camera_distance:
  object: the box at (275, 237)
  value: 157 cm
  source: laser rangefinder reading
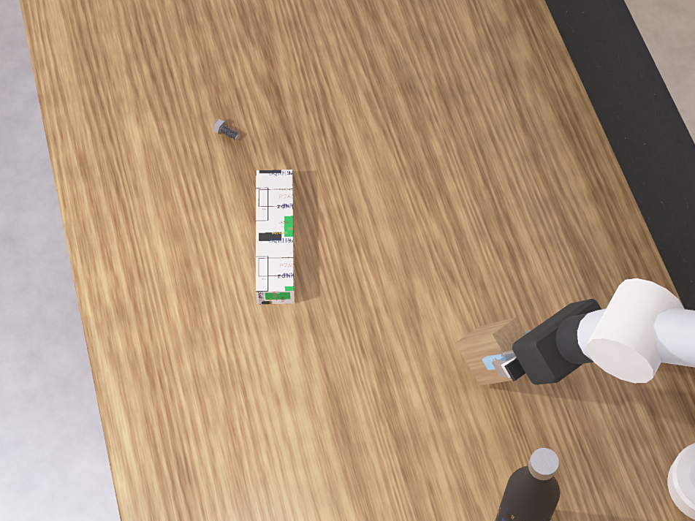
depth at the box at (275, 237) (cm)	157
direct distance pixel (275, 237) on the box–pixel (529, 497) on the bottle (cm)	47
